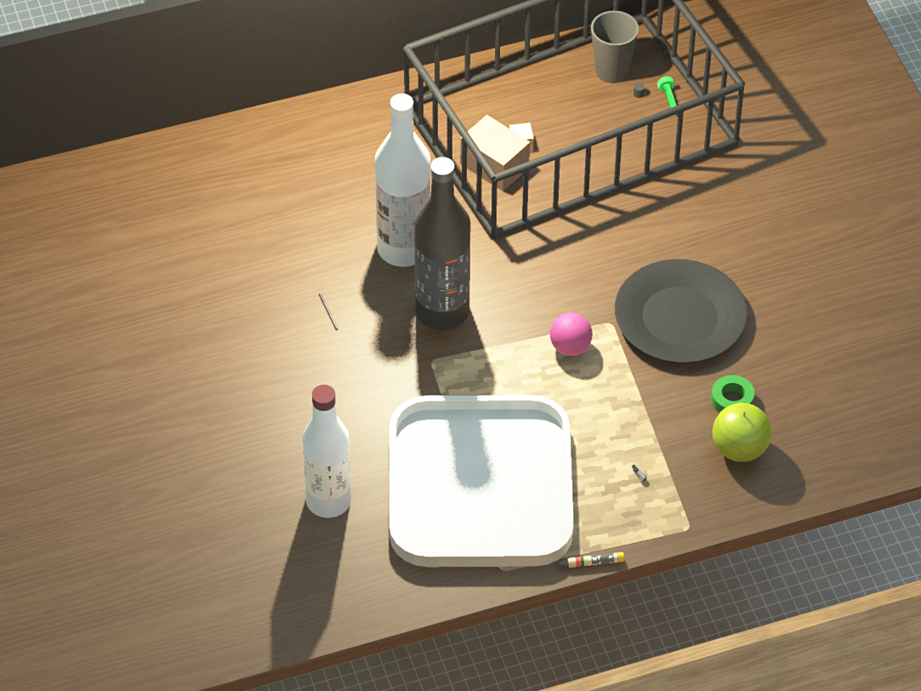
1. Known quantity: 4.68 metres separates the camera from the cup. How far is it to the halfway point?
2.34 metres
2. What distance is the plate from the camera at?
approx. 4.48 metres
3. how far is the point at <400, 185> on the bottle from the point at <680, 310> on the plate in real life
approx. 0.43 metres
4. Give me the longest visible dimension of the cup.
approx. 0.11 metres
